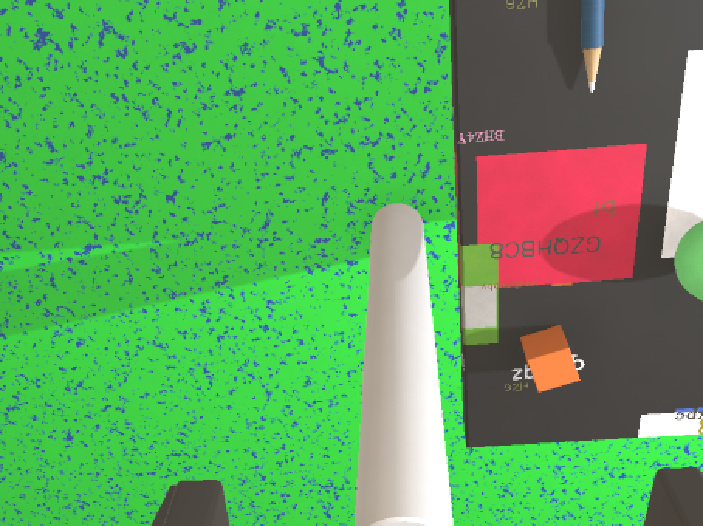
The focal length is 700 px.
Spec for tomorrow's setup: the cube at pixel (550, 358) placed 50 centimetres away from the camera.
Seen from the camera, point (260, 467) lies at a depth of 148.5 centimetres.
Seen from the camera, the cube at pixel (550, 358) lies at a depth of 48.2 centimetres.
